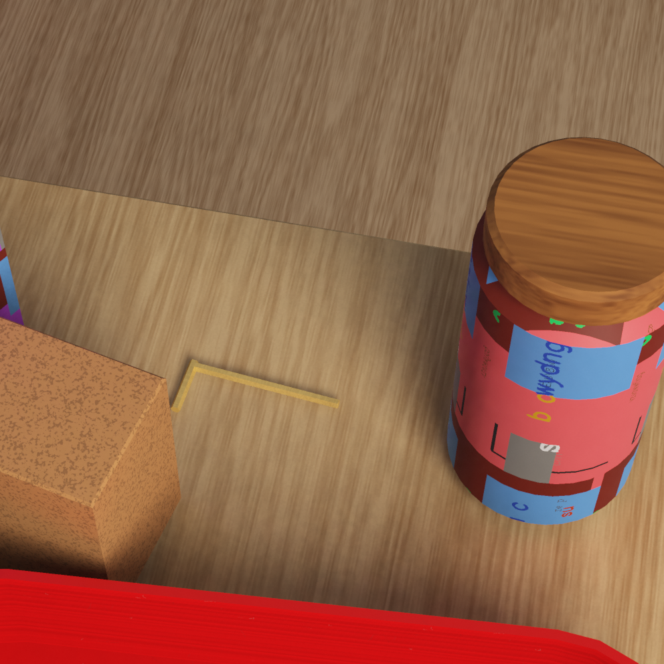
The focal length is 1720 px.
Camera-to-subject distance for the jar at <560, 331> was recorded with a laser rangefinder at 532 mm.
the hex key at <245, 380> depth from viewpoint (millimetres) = 668
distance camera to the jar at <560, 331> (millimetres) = 532
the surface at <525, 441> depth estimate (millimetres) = 585
